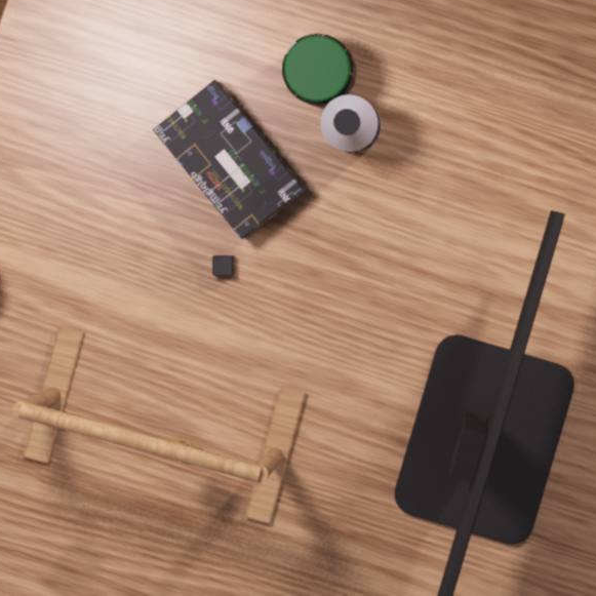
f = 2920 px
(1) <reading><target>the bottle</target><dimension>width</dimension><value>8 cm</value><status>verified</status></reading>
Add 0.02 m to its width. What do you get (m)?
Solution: 0.1 m.
